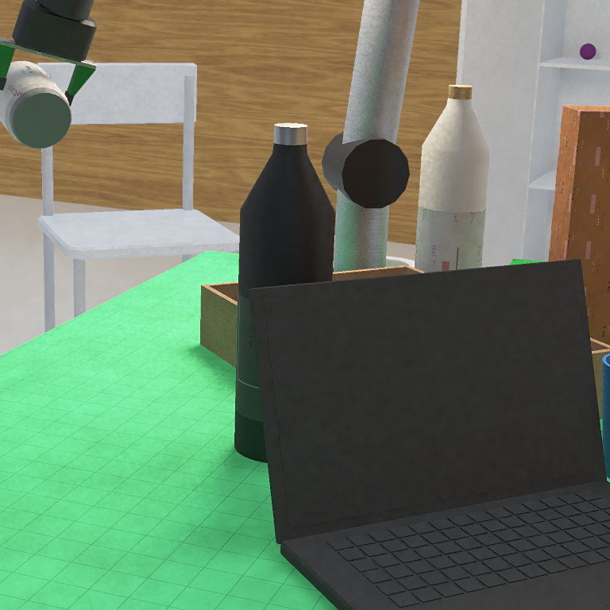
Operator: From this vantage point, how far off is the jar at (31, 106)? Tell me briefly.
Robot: 1.497 m, roughly.
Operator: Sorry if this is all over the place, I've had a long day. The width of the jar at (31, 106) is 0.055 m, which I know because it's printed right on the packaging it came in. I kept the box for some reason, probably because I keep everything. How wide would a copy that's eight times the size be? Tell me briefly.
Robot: That would be 0.44 m.
